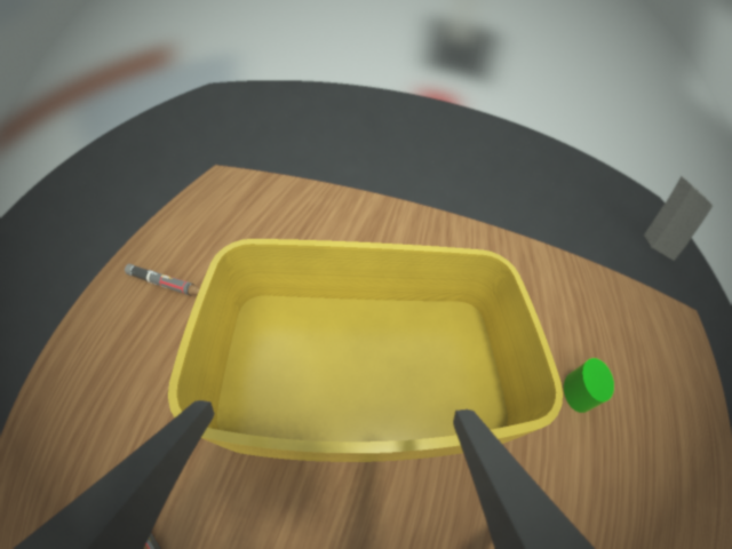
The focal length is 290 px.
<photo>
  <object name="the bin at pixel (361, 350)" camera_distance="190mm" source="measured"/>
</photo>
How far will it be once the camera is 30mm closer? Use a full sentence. That would be 160mm.
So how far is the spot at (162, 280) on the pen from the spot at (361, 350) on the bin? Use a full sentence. The 3D distance between the spot at (162, 280) on the pen and the spot at (361, 350) on the bin comes to 178mm.
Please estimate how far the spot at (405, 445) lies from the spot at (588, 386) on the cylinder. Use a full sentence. The 3D distance between the spot at (588, 386) on the cylinder and the spot at (405, 445) comes to 156mm.
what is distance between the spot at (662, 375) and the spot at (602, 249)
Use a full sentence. Taking depth into account, the spot at (662, 375) and the spot at (602, 249) are 1953mm apart.
